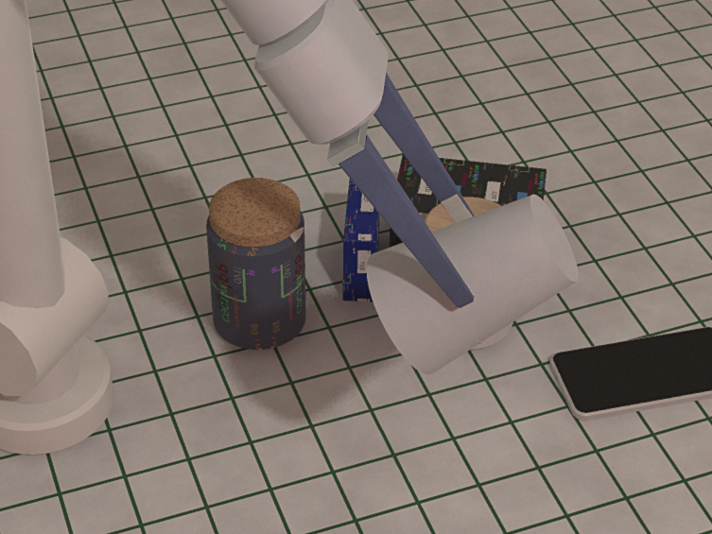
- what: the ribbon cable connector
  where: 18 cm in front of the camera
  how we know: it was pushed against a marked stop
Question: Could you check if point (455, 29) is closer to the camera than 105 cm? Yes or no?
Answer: No.

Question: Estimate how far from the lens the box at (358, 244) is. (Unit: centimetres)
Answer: 130

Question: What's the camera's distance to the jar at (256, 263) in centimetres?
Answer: 123

